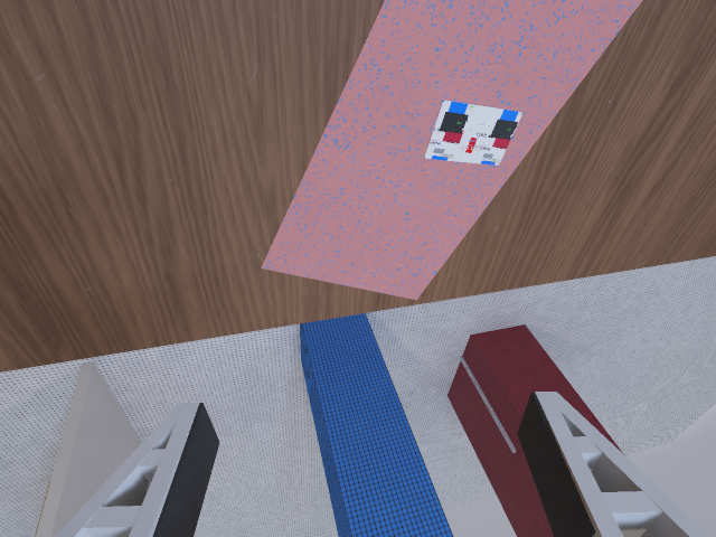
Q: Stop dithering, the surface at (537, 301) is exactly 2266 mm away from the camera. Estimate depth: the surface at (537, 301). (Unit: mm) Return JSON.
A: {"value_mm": 2266}
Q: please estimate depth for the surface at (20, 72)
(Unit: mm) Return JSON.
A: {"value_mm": 270}
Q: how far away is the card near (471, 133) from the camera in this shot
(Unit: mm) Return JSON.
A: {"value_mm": 394}
